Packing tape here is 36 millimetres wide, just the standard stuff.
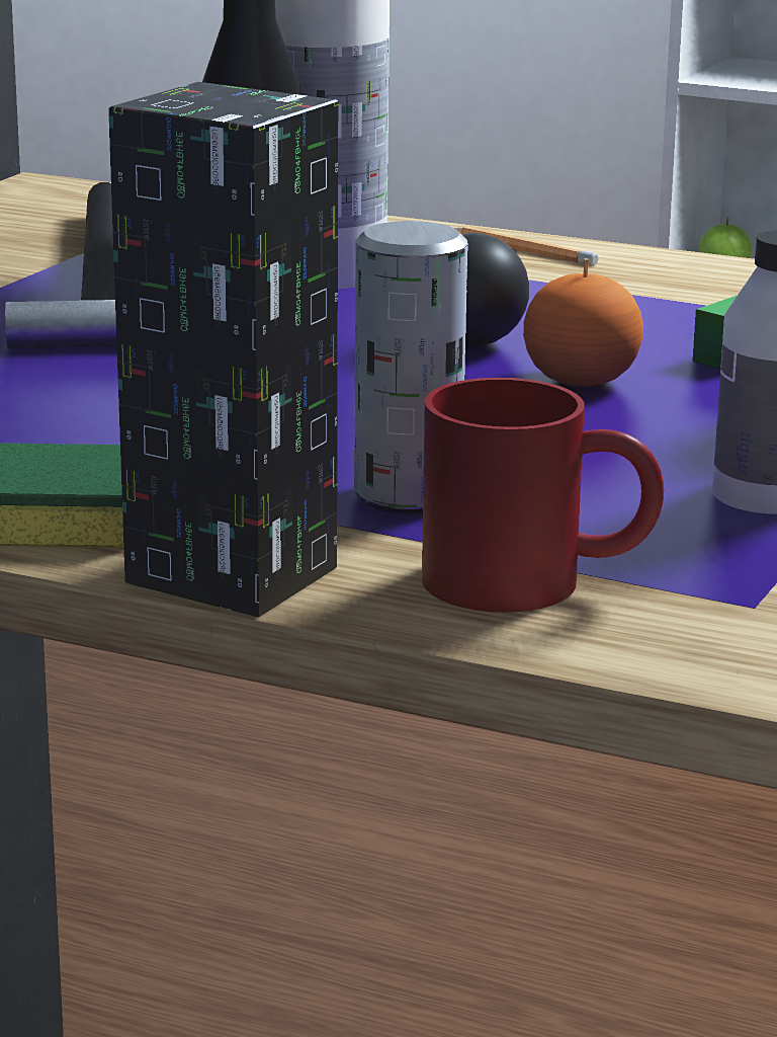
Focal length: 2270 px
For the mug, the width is 105 millimetres.
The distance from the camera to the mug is 976 millimetres.
